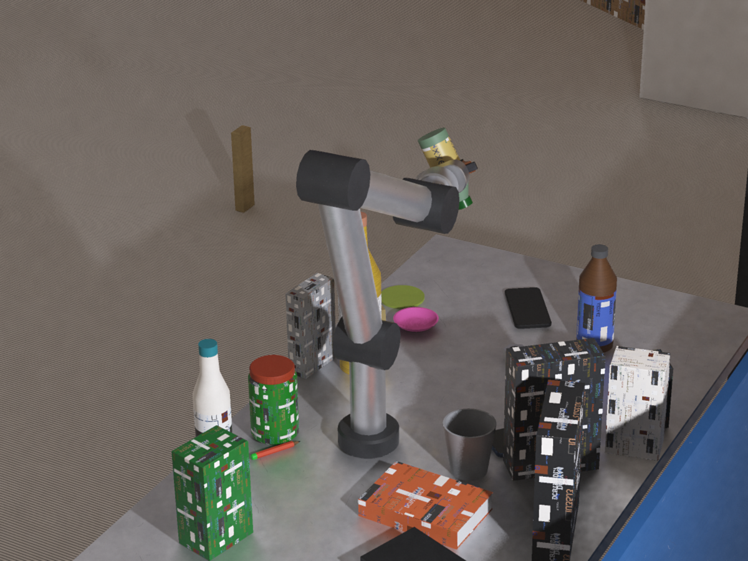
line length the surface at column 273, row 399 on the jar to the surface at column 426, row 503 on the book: 0.33 meters
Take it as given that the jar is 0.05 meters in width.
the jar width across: 0.05 meters
